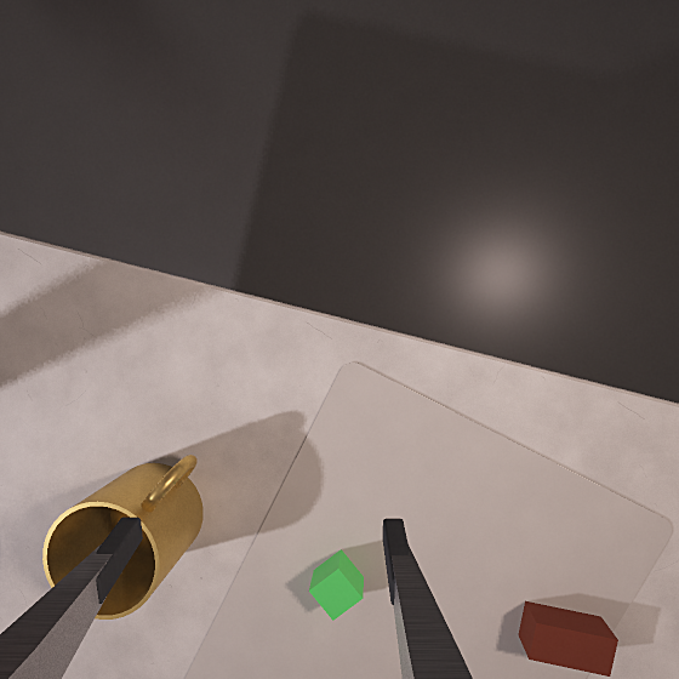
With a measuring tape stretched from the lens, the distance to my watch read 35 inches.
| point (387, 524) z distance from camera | 5.1 inches. |
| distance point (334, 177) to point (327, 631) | 35.9 inches. |
